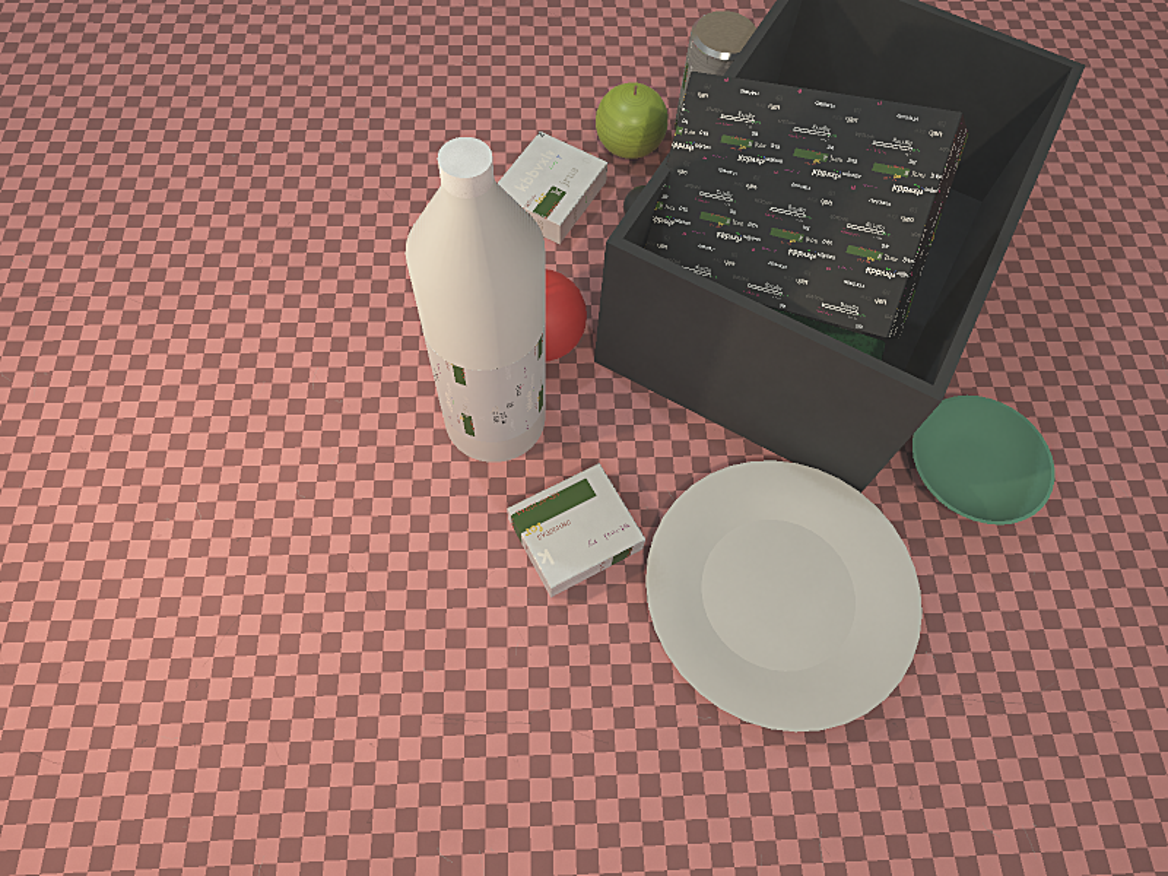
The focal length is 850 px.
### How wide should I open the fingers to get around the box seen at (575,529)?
0.086 m

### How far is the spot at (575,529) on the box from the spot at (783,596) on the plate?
0.175 m

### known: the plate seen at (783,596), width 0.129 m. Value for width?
0.129 m

